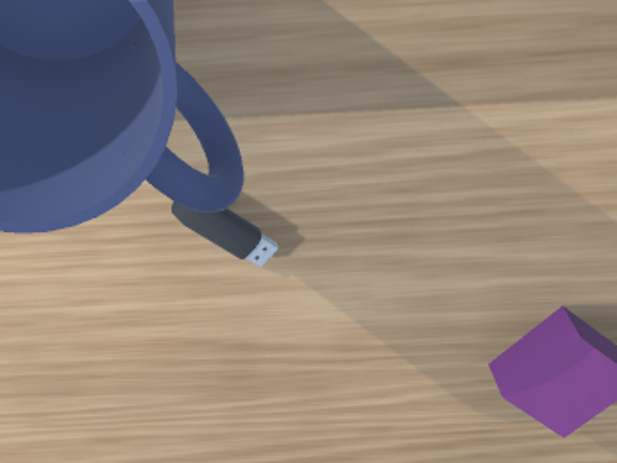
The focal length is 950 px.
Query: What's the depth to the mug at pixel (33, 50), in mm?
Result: 298 mm.
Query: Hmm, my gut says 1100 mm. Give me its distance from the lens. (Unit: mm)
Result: 298 mm.
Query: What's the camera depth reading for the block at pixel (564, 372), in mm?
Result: 382 mm.
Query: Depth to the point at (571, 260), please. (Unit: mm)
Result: 378 mm.
